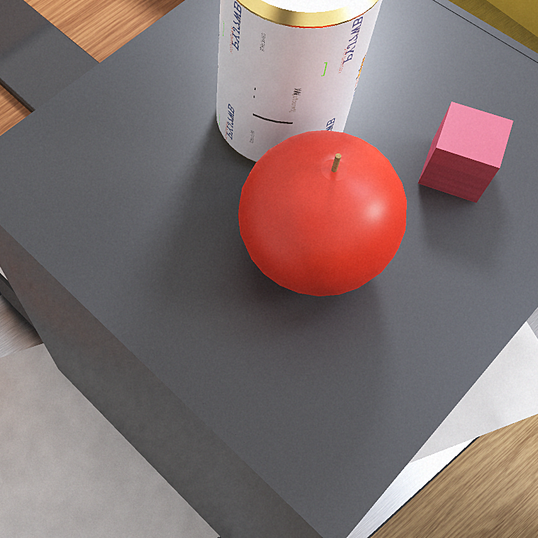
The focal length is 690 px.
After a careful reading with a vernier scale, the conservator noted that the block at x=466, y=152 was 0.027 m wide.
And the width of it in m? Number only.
0.027
